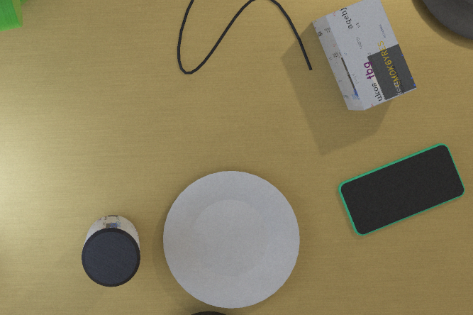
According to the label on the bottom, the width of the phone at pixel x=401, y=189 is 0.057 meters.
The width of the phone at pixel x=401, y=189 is 0.057 meters.
